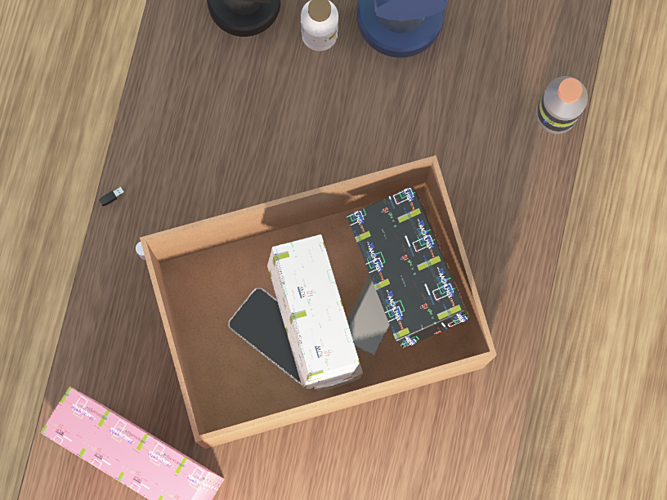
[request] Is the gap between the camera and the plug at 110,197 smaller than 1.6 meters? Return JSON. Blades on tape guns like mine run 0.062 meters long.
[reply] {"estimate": false}
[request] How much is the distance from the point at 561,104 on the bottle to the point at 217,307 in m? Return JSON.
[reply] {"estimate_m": 0.52}
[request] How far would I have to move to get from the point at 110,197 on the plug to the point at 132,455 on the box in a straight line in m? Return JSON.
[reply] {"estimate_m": 0.46}
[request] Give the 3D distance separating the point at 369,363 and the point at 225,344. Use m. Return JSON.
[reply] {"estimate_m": 0.19}
